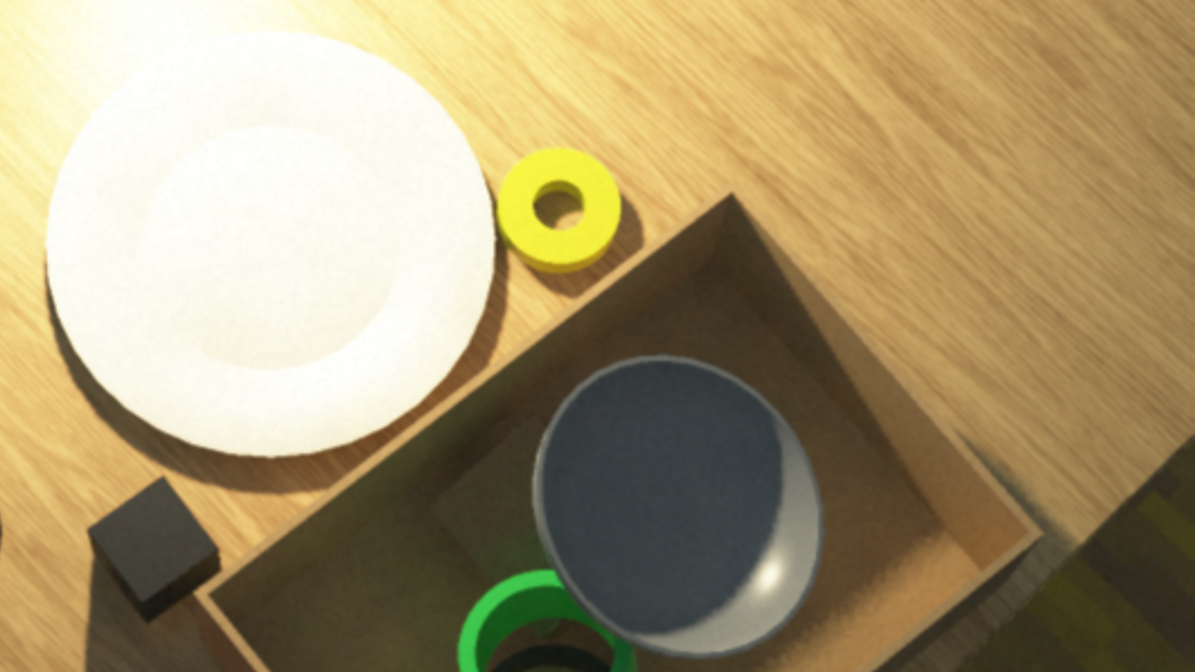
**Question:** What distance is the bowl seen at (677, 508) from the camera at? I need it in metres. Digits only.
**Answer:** 1.93

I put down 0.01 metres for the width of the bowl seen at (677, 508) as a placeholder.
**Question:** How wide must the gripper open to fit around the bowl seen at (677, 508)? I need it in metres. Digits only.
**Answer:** 0.16

